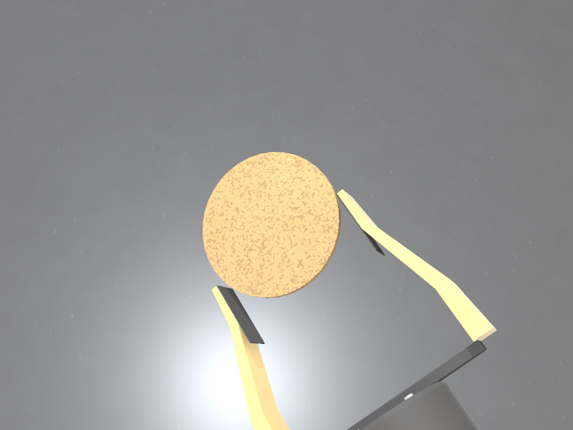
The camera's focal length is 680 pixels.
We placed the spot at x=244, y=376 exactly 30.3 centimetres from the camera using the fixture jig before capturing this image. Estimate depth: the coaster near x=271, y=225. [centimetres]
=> approximately 32.1 centimetres
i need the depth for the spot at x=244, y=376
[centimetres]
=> 30.3 centimetres
